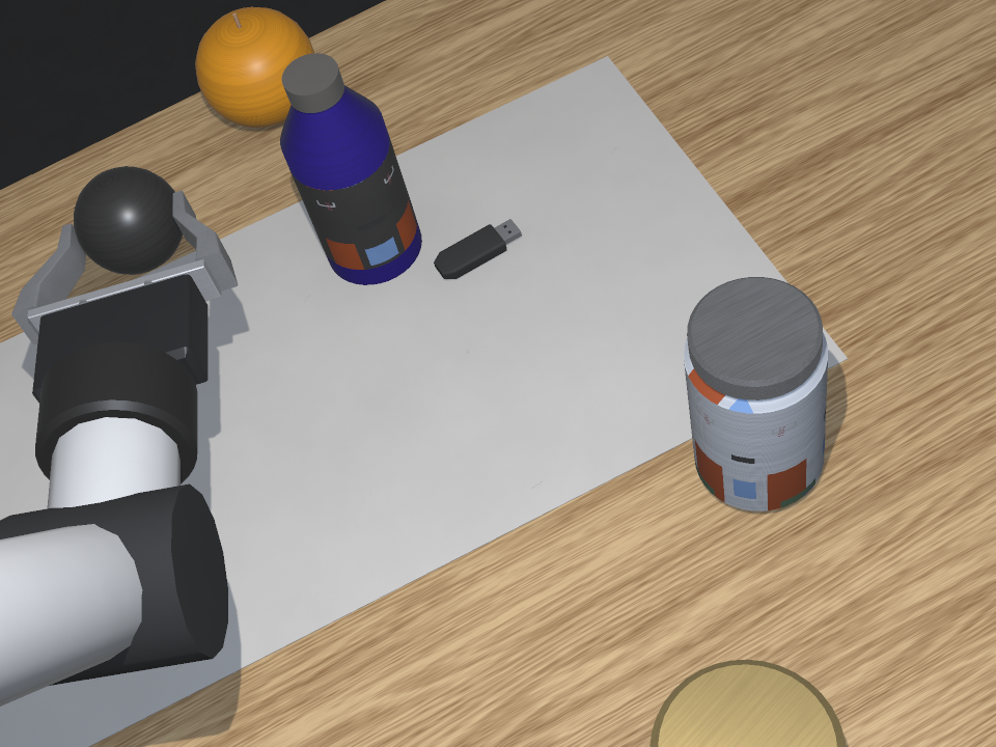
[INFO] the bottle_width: 56 mm
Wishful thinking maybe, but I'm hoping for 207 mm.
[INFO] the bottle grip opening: 56 mm
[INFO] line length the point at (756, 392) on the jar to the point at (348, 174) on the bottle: 262 mm
